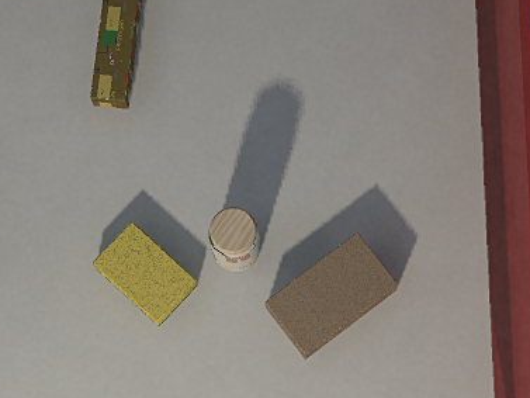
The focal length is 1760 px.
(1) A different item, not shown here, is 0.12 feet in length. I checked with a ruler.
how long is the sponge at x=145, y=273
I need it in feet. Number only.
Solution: 0.4
